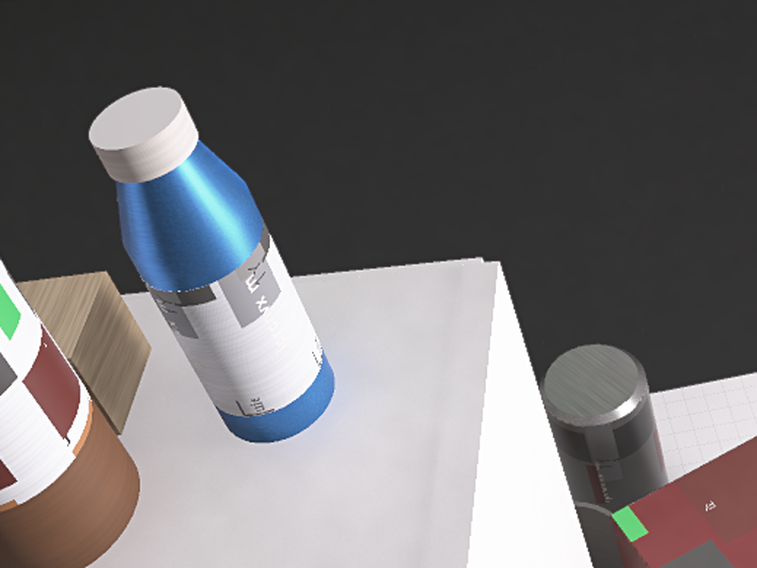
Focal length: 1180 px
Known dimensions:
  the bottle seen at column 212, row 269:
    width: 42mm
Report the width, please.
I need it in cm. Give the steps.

Real span = 4.2 cm (from the question)
No estimate is needed, so the answer is 4.2 cm.
